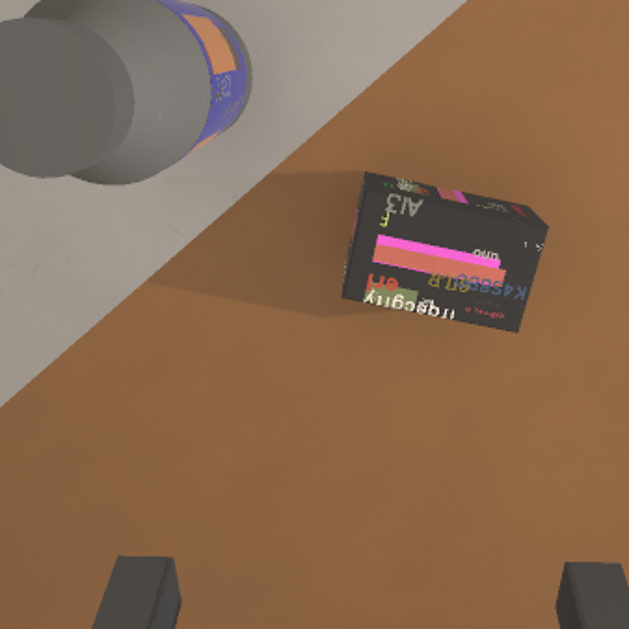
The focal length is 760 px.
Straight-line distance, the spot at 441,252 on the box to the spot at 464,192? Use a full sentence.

A straight line from the spot at 441,252 on the box to the spot at 464,192 would be 3.8 cm long.

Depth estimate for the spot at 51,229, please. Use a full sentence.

The range from the camera to the spot at 51,229 is 29.3 cm.

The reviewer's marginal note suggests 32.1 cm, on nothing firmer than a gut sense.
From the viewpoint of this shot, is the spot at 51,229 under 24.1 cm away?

No

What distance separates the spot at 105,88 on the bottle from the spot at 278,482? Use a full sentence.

As the crow flies, the spot at 105,88 on the bottle to the spot at 278,482 is 21.3 cm.

